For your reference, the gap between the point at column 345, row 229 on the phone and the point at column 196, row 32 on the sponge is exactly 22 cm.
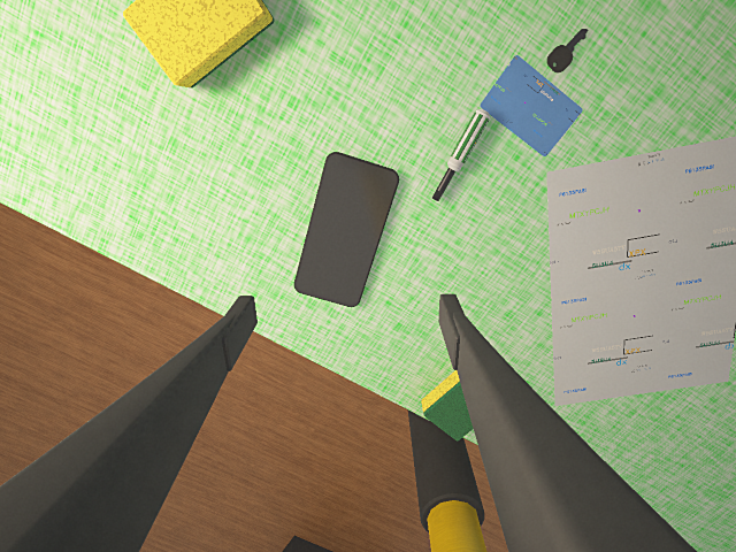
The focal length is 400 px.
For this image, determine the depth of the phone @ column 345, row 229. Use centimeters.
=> That's 44 cm.
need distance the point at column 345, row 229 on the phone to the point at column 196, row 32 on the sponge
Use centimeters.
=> Based on your figure, 22 cm.
